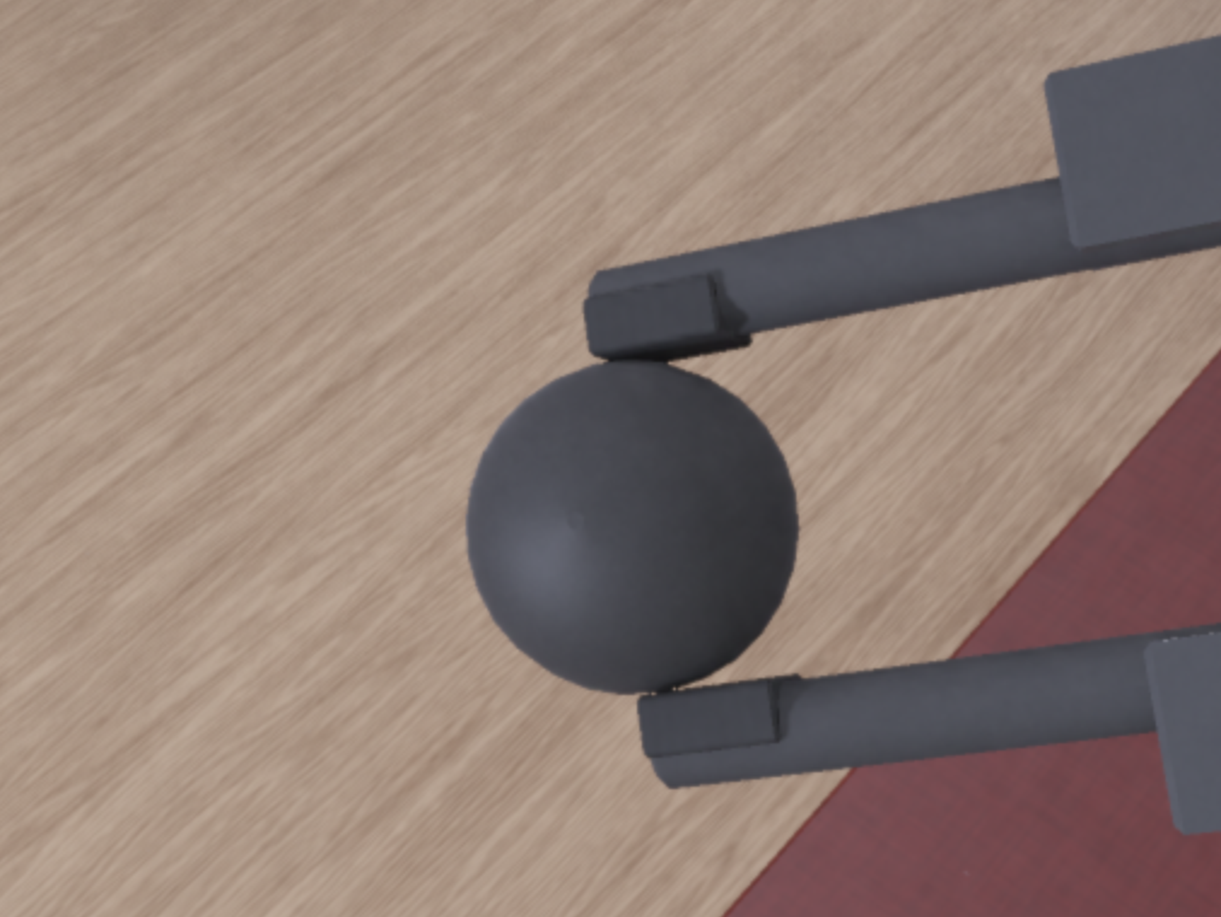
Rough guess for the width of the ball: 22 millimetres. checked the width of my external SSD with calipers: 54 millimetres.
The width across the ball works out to 41 millimetres.
